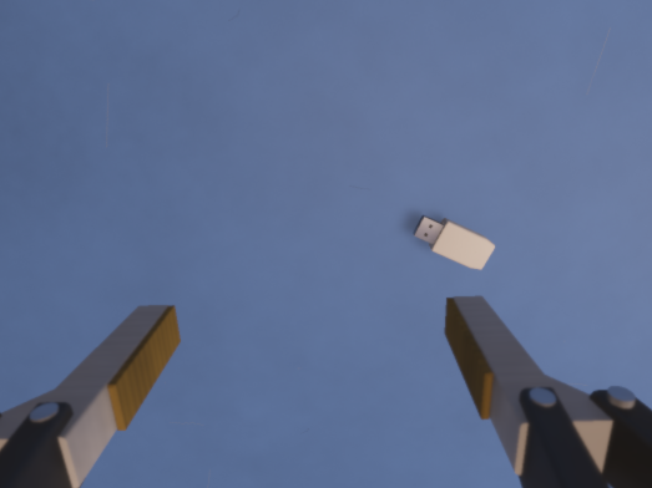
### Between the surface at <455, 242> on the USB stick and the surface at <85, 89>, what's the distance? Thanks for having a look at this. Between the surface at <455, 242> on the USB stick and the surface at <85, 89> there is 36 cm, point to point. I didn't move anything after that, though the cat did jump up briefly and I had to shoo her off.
36 cm

